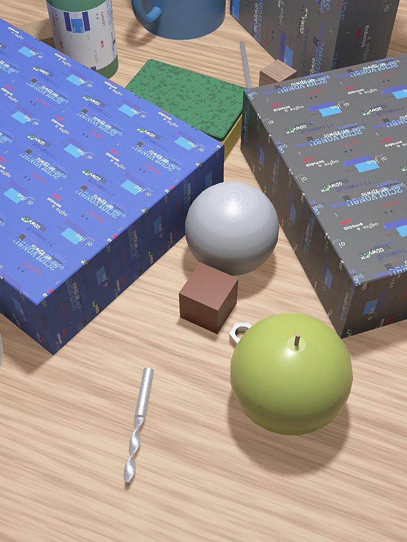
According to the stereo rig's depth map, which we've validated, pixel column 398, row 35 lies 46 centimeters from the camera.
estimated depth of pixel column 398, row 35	46 centimeters.
